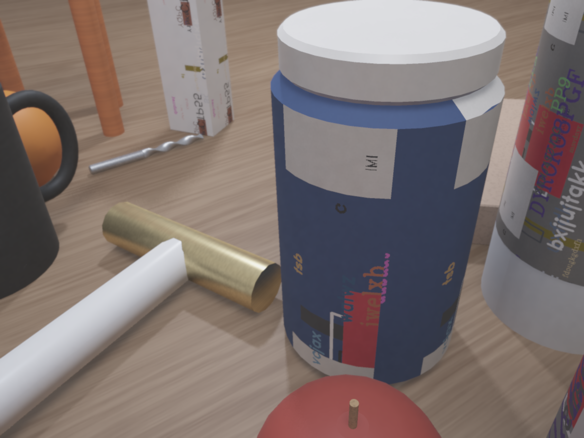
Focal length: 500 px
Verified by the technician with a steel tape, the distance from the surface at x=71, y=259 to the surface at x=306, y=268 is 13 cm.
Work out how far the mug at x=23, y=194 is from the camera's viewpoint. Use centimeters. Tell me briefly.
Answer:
Depth: 20.1 cm.
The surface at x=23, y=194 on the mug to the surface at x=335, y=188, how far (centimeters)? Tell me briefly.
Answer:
It comes to 14.1 cm.
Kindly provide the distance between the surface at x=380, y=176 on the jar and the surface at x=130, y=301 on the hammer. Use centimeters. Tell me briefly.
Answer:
I get 10.8 cm.
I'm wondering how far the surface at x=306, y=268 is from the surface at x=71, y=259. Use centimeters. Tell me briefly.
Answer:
It's 13 cm, as stated.
